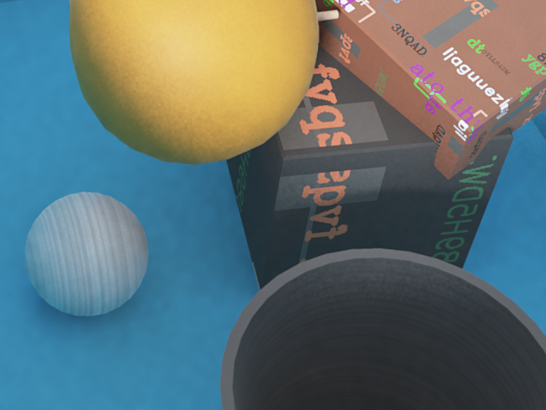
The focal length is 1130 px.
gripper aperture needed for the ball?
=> roughly 3.9 cm
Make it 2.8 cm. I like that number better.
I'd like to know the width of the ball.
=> roughly 3.9 cm
